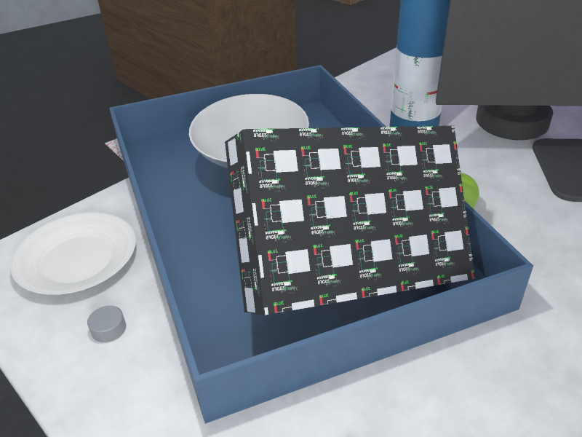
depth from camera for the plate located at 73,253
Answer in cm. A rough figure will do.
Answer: 81 centimetres
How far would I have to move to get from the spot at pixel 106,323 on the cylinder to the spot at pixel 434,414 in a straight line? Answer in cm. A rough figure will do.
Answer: 39 centimetres
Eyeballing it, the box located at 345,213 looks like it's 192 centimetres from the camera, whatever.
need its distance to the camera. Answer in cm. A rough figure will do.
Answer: 62 centimetres
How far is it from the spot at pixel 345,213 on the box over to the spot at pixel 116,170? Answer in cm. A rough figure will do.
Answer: 167 centimetres
